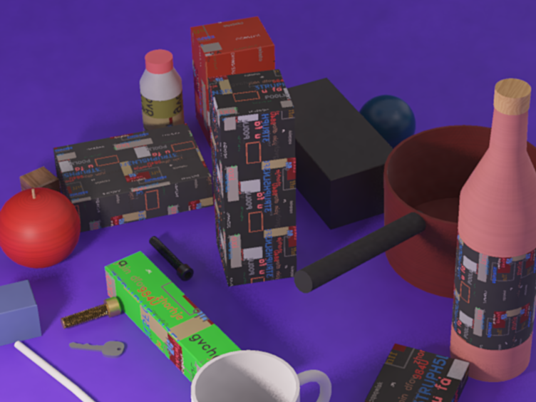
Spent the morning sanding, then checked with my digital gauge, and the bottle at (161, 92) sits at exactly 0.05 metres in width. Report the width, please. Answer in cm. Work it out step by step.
True size = 5.0 cm (your figure)
So the width is 5.0 cm.
